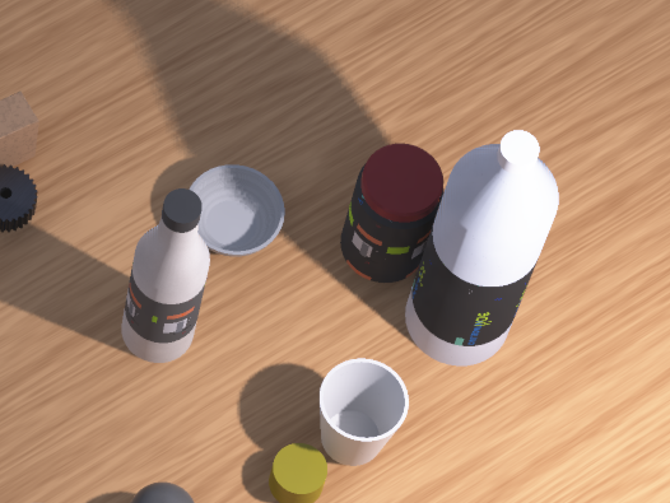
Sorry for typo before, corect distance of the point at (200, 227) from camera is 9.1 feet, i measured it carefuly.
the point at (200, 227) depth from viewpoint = 9.1 feet
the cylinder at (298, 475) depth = 8.8 feet
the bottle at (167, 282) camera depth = 8.6 feet
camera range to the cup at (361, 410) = 9 feet
